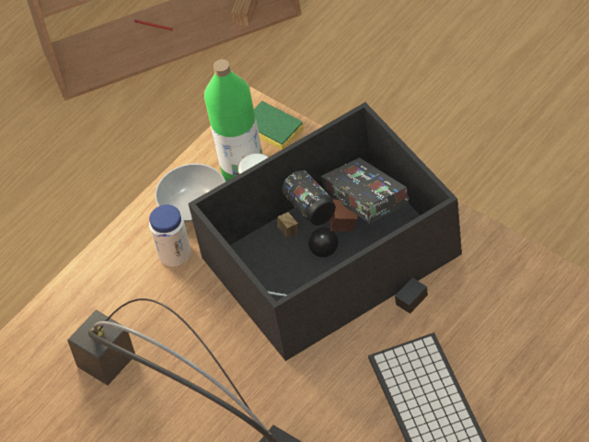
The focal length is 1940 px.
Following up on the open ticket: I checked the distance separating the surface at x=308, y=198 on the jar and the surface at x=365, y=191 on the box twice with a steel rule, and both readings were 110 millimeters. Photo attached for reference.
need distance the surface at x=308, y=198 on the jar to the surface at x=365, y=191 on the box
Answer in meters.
0.11

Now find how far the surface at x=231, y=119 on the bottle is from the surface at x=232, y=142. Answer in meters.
0.07

